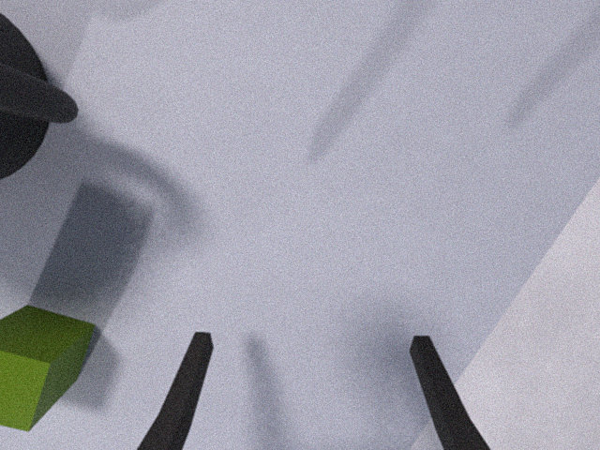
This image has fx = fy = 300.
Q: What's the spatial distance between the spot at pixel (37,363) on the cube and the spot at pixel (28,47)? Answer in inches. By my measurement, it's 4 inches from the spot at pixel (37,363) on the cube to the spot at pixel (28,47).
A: 4
